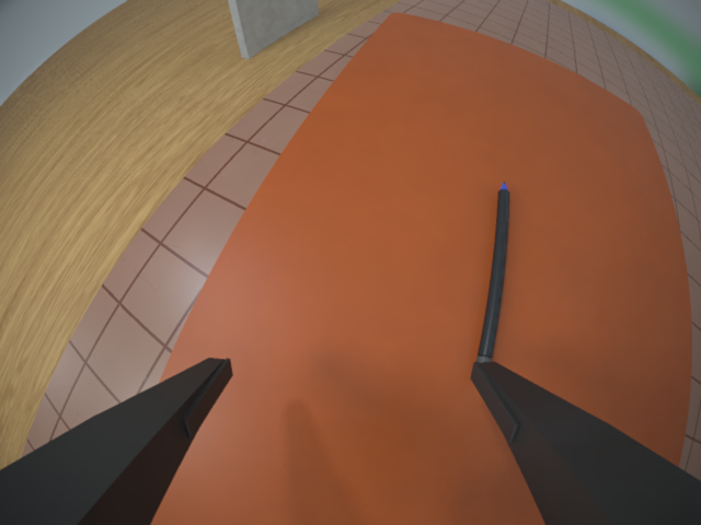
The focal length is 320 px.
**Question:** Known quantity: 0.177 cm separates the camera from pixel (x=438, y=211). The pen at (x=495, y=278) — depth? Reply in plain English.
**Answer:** It's about 0.153 metres away.

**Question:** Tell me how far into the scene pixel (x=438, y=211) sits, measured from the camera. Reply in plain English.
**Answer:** That 0.177 cm doesn't fit this picture. I'd estimate 0.177 metres.

